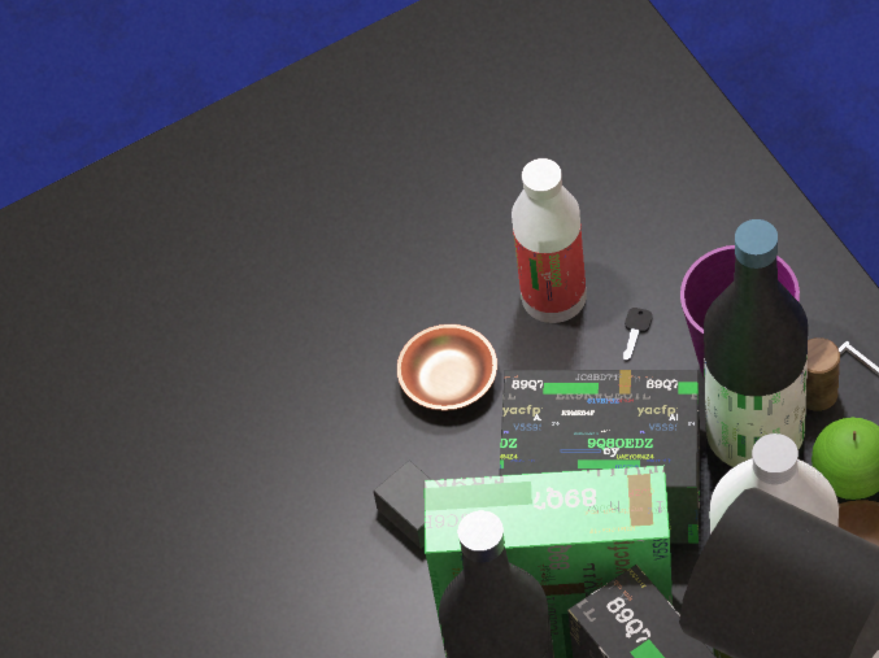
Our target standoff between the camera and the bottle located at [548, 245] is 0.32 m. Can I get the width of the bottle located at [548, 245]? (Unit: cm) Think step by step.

Distance ≈ 230.2 cm
Opposite edges: (516, 244), (580, 237)
Size in pixels = sqrt((580 - 516)^2 + (244 - 237)^2) = 64 px
Focal length ≈ 2940 px
Physical size = distance * size in pixels / focal length = 230.2 * 64 / 2940 = 5.0 cm
